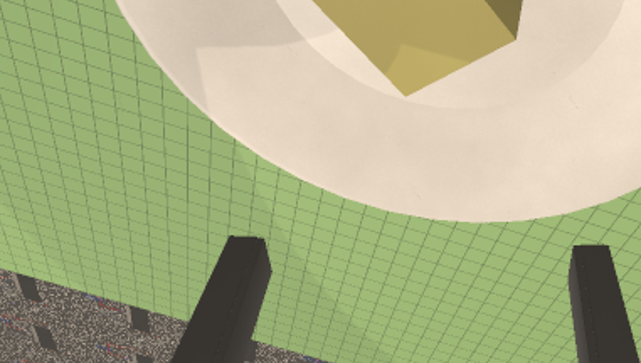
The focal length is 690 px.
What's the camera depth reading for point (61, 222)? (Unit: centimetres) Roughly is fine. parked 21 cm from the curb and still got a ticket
44 cm.
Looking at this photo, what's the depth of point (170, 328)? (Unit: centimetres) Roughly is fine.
217 cm.
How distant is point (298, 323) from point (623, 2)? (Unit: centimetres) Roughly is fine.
31 cm.
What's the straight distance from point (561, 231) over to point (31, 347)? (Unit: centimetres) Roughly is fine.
251 cm.
